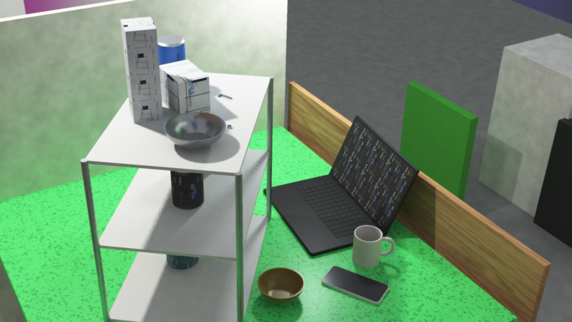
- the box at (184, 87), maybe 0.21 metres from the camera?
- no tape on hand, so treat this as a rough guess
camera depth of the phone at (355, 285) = 1.78 metres.
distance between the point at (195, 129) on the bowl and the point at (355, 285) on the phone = 0.58 metres.
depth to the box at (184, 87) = 1.57 metres.
